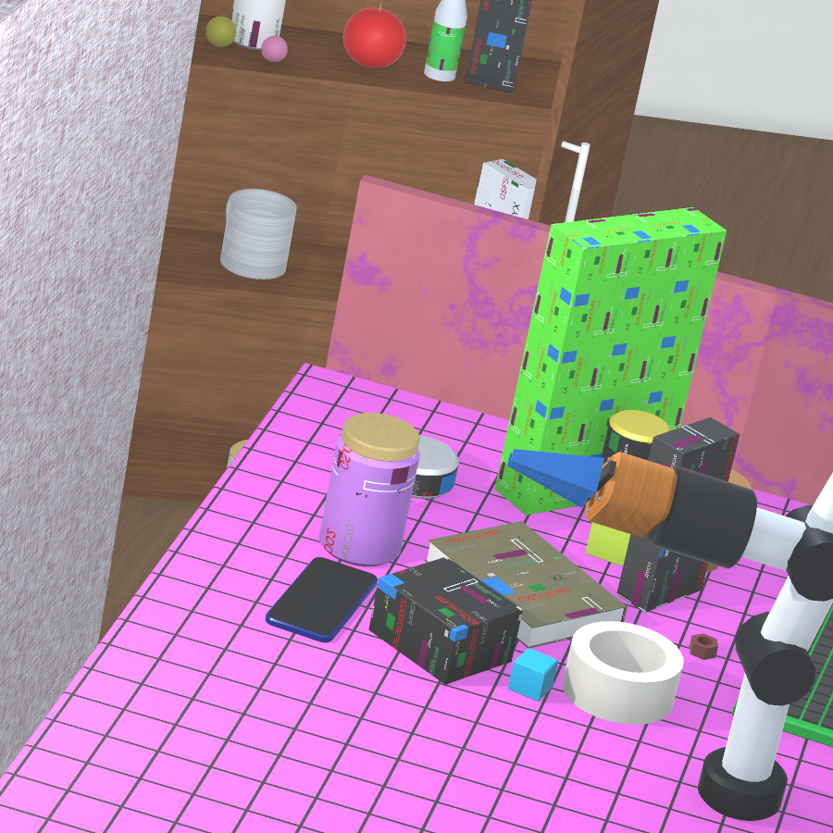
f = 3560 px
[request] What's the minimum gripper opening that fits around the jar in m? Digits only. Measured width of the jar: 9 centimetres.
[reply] 0.09
